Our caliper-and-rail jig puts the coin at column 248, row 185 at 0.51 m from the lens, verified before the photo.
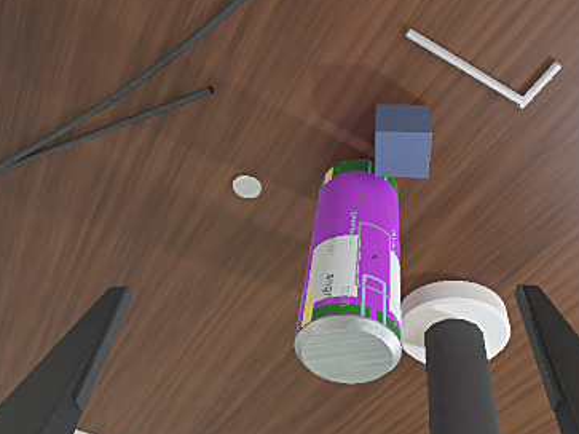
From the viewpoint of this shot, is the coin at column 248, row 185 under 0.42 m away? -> no
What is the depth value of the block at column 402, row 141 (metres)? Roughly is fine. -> 0.4 m
